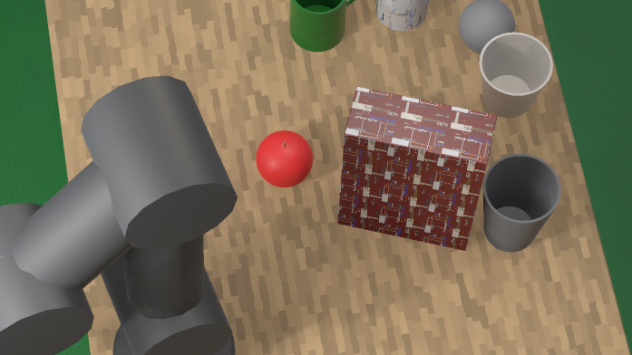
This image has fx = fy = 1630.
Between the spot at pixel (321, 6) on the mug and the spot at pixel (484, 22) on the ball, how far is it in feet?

roughly 0.7 feet

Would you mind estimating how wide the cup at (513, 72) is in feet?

roughly 0.3 feet

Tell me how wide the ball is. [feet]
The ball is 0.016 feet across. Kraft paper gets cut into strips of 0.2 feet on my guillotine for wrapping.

That 0.016 feet doesn't fit this picture. I'd estimate 0.2 feet.

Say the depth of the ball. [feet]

roughly 6.6 feet

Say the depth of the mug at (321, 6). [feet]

roughly 6.8 feet

